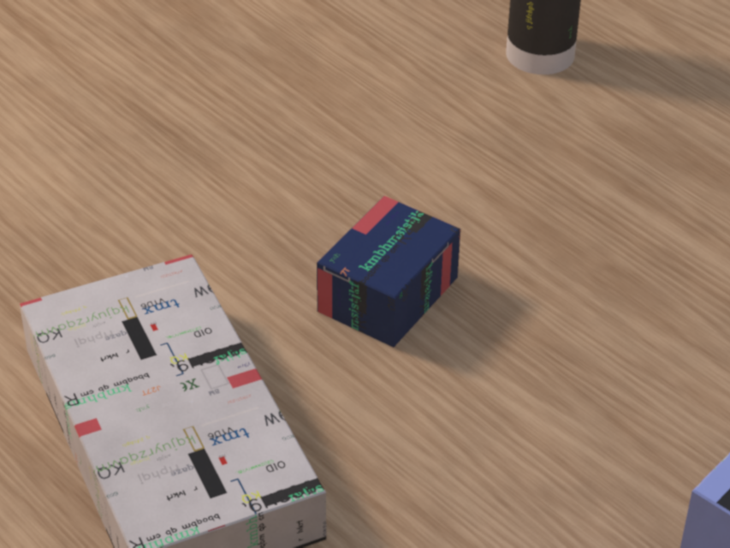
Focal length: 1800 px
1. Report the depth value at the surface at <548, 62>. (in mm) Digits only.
1132
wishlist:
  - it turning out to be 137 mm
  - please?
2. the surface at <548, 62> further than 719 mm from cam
yes
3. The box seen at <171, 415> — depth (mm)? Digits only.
873
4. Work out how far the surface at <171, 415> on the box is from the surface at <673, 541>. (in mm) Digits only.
250
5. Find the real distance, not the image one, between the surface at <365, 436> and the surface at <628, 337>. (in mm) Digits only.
159
